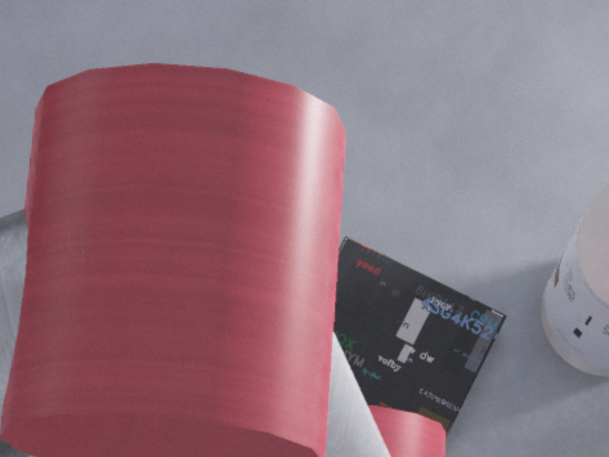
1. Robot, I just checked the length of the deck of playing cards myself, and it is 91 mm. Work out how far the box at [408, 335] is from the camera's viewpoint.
Around 1073 mm
